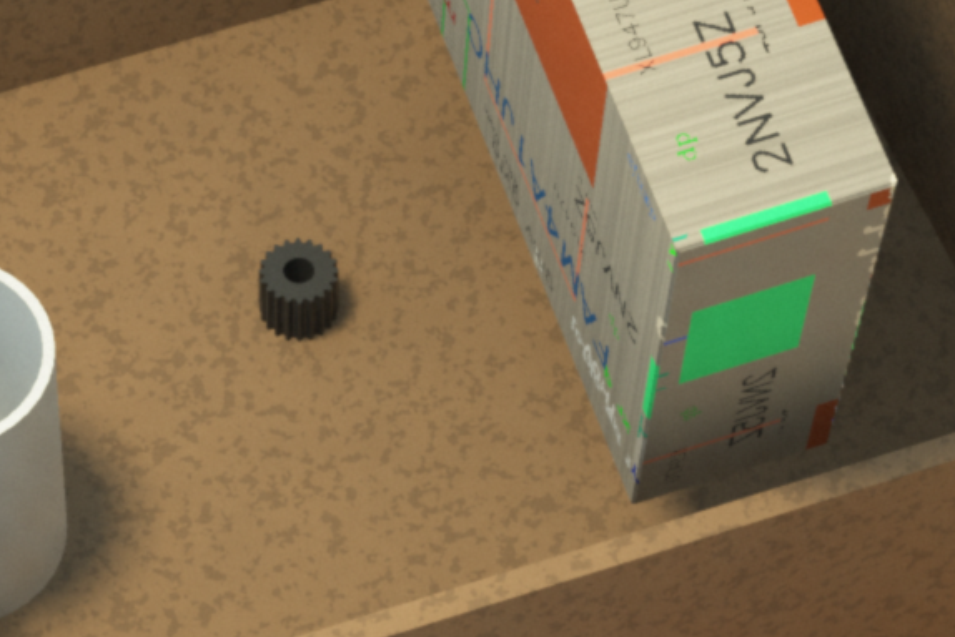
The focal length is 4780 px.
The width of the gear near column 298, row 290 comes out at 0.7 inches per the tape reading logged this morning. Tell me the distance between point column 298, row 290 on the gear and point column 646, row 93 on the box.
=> Approx. 7.5 inches
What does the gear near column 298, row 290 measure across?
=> 0.7 inches
